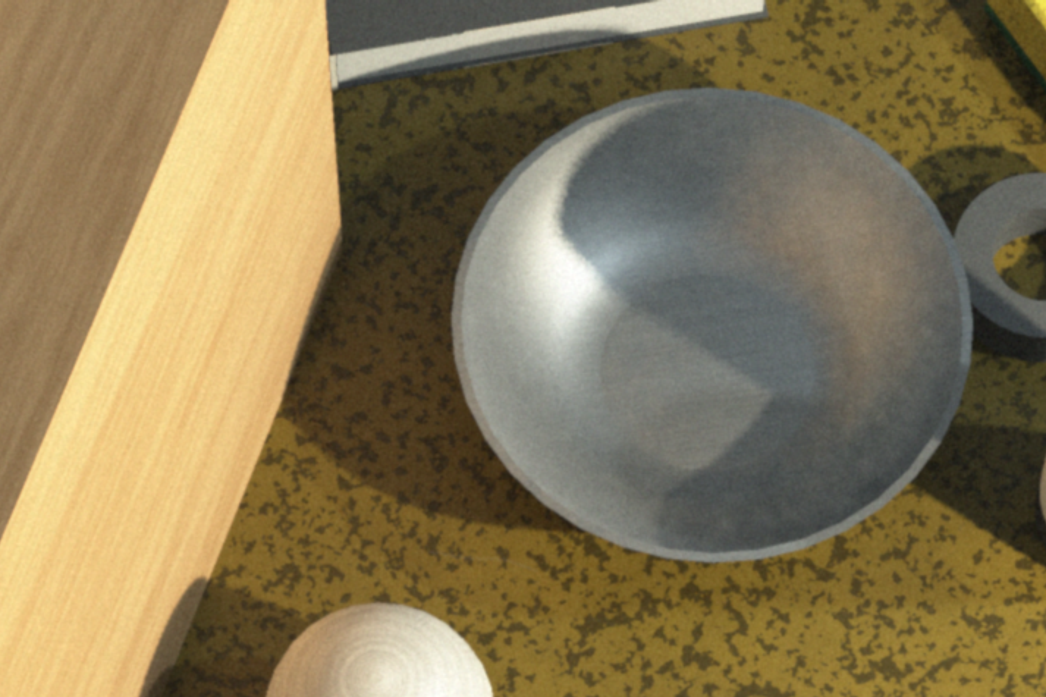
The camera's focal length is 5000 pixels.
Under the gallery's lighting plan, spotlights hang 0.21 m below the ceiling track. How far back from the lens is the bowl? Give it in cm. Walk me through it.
Physical span ≈ 15.9 cm
Edges: (452, 325), (971, 325)
Span in pixels = 971 - 452 = 519 px
Depth = focal length · physical span / span in pixels = 5000 · 15.9 / 519 = 153.2 cm
